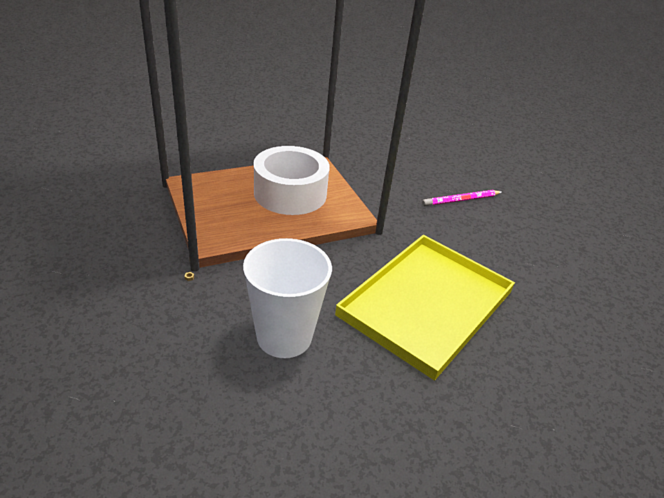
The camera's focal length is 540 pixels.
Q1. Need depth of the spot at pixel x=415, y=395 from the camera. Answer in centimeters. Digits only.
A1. 53.7

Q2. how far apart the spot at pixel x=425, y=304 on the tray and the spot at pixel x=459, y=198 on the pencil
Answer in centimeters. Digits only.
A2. 24.4

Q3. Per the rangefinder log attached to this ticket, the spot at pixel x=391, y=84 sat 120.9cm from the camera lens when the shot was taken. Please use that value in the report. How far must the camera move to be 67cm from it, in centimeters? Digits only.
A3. 53.9

